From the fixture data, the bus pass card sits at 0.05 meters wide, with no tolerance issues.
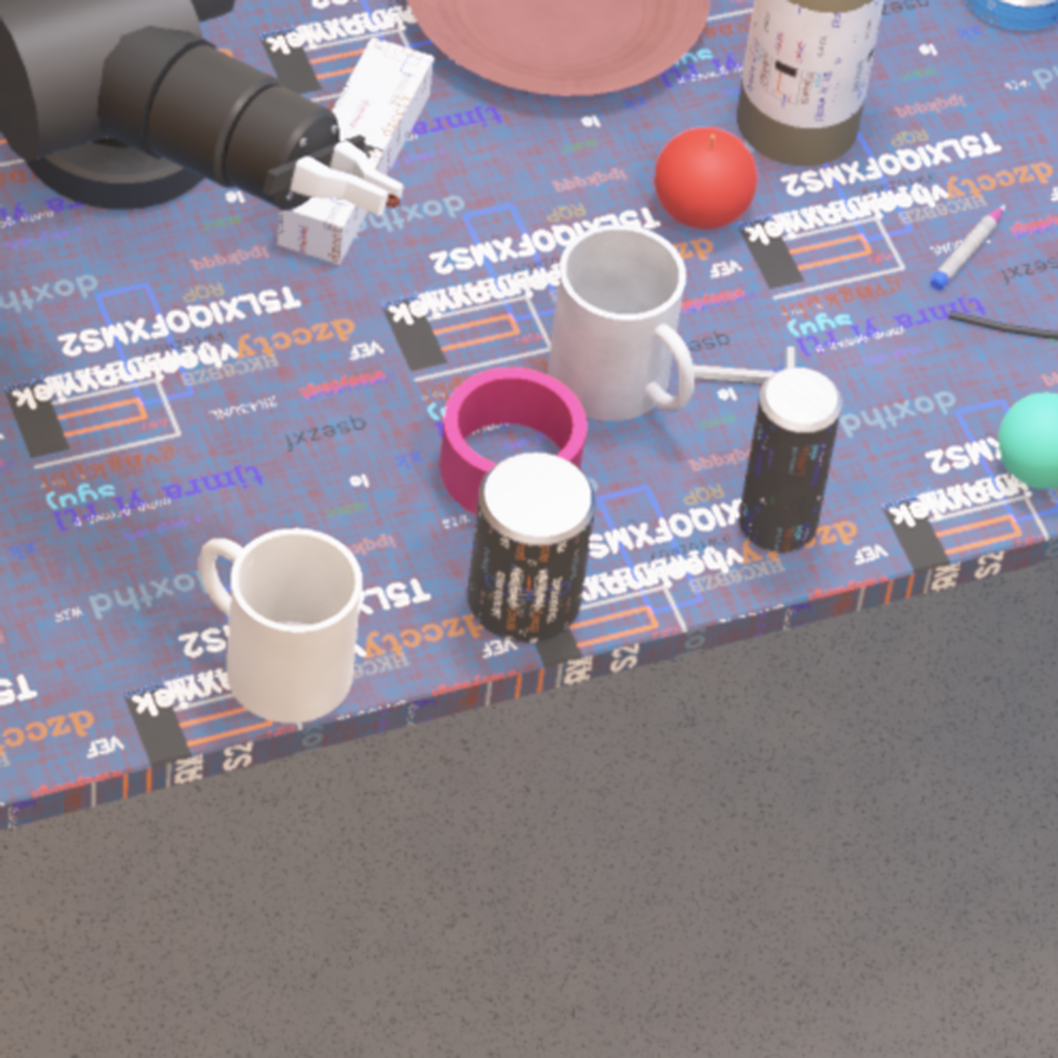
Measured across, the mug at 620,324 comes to 0.08 meters.
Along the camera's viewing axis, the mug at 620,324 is 3.34 meters out.
